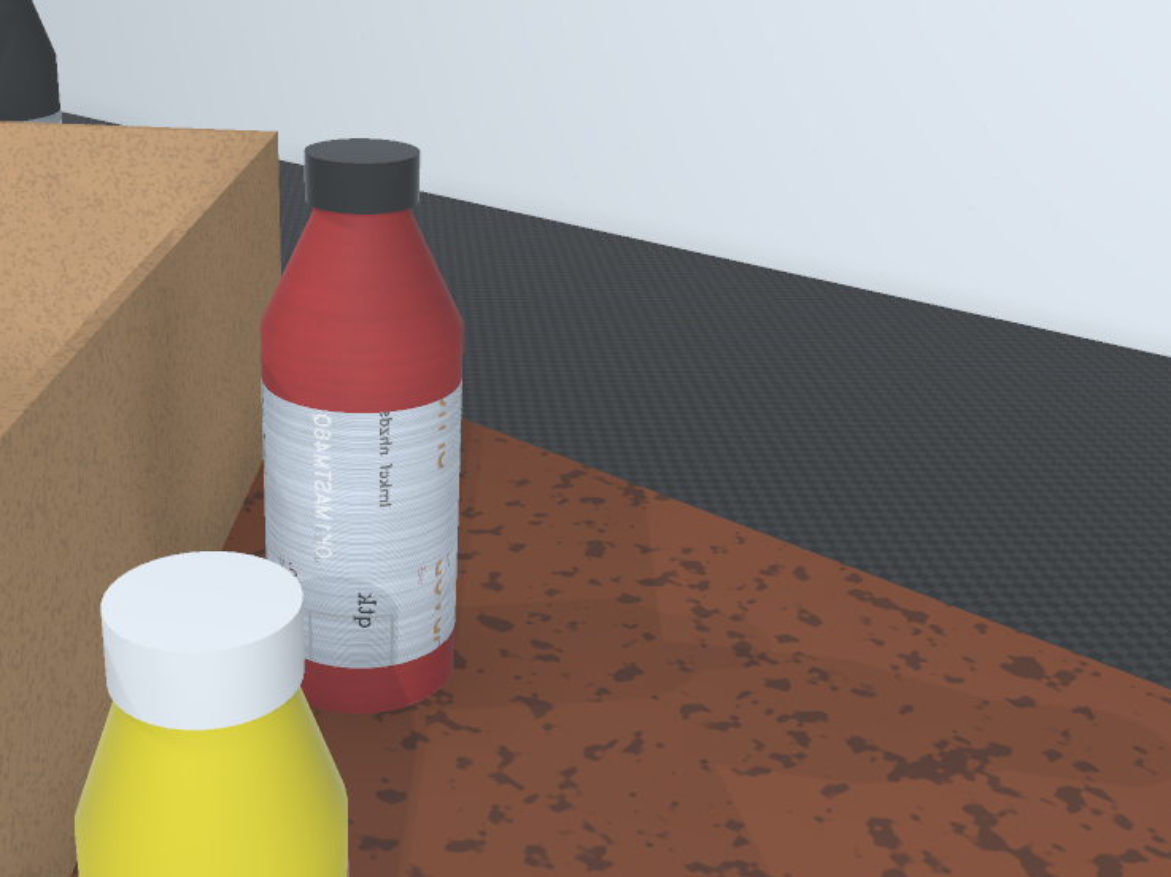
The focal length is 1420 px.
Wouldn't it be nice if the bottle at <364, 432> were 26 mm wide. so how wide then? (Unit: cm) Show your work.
Distance ≈ 38.4 cm
Opposite edges: (262, 425), (459, 425)
Size in pixels = 459 - 262 = 197 px
Real size = distance × size in pixels / focal length = 38.4 × 197 / 1420 = 5.3 cm
